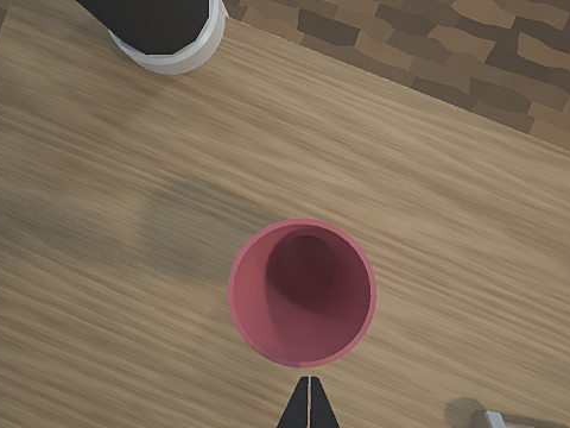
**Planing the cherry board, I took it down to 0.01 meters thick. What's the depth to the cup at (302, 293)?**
approximately 0.25 meters

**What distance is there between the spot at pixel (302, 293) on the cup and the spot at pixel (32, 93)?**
approximately 0.28 meters

